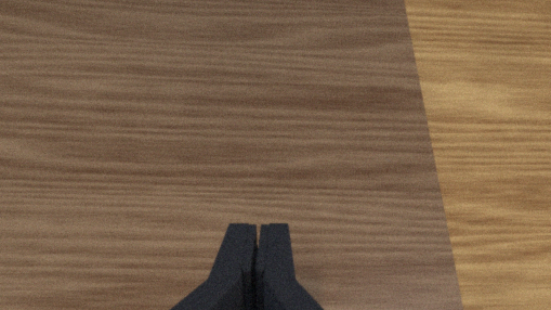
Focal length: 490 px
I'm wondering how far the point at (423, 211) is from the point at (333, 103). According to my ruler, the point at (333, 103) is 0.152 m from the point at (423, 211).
0.152 m

